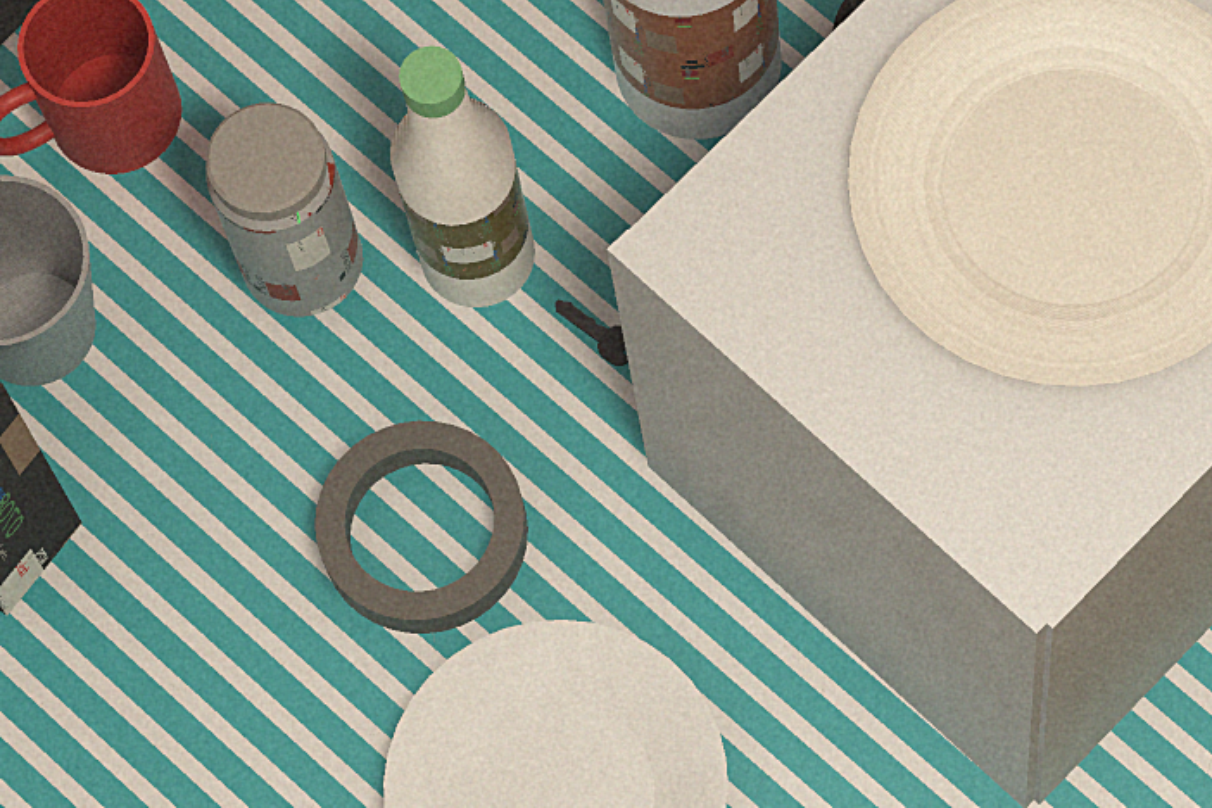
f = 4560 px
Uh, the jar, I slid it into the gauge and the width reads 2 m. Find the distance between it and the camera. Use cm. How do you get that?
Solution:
2 m can't be right, so I'll go by the picture.
True span ≈ 6.2 cm
Endpoints: (225, 232), (341, 186)
Span in the image = √((341 − 225)² + (232 − 186)²) = 125 px
Distance = focal length × true span / span in the image = 4560 × 6.2 / 125 = 226.2 cm
